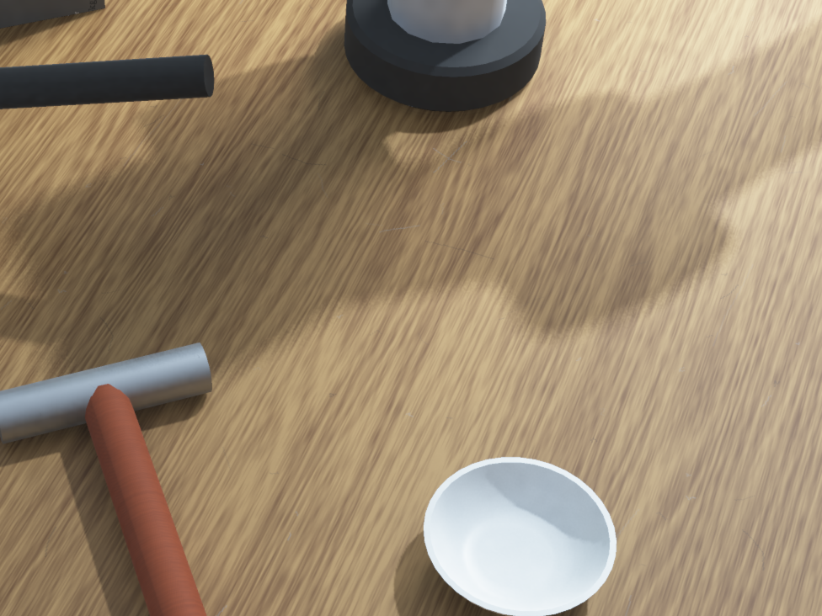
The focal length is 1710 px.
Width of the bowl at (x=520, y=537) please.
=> About 0.091m across.
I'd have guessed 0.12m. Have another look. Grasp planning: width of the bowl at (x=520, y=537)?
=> My estimate is 0.091m.
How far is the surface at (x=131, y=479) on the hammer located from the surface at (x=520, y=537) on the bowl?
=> They're about 0.191m apart.
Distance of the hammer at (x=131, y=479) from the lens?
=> Looks like 0.826m.
